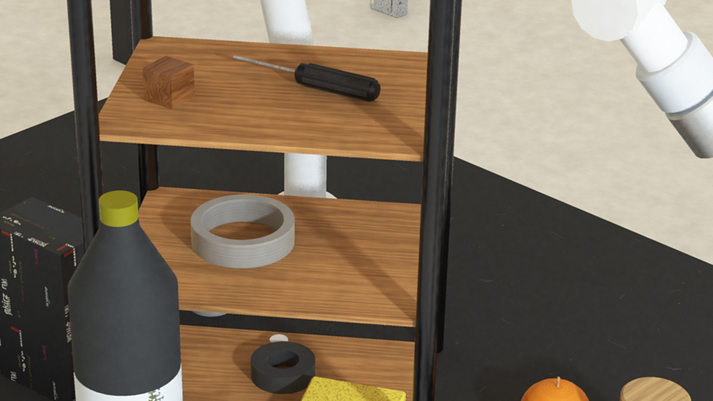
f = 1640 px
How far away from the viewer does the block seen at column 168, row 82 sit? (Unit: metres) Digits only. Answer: 1.4
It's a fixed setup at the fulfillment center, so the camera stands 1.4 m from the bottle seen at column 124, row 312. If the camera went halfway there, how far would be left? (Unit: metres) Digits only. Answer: 0.7
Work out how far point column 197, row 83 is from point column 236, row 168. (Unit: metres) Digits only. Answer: 0.6
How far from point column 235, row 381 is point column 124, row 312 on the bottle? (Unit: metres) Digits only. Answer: 0.4
